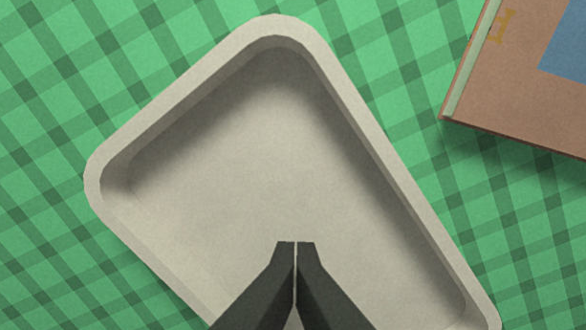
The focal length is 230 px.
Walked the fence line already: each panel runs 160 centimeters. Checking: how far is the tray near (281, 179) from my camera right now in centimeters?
11.6
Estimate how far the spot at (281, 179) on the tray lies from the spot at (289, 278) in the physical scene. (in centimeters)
4.7
